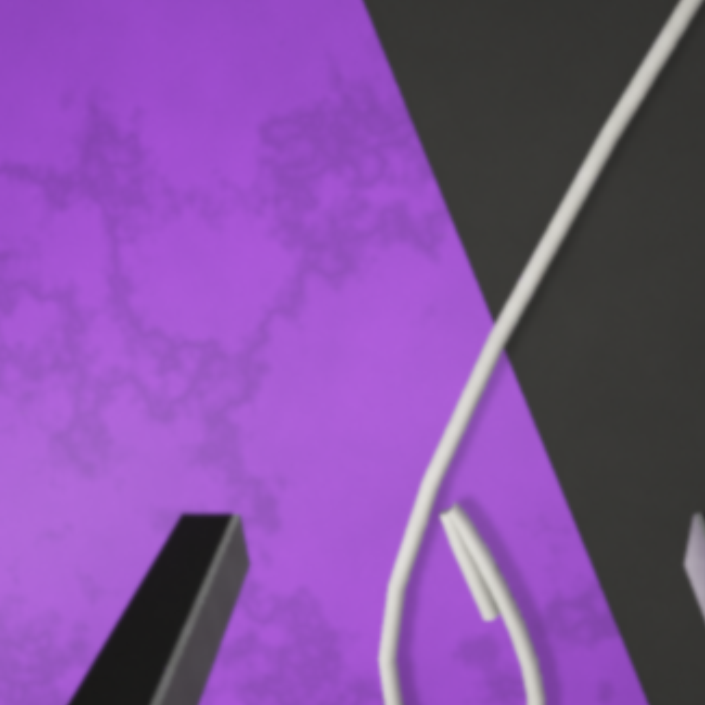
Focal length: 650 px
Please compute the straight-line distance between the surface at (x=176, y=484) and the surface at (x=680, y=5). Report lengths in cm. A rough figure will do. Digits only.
23
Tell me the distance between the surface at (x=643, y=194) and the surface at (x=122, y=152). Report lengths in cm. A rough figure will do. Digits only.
18
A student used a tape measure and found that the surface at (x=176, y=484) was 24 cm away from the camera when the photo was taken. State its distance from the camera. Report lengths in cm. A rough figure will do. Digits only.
24
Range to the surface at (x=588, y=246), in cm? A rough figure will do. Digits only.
19
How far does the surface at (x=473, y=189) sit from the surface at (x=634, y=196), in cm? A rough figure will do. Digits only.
5
